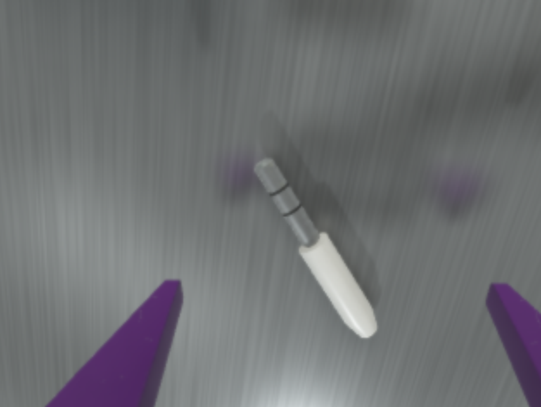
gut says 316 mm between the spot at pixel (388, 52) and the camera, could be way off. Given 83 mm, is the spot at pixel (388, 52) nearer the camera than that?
No
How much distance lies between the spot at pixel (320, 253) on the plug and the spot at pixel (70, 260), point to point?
88 mm
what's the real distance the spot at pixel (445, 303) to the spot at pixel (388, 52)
83 mm
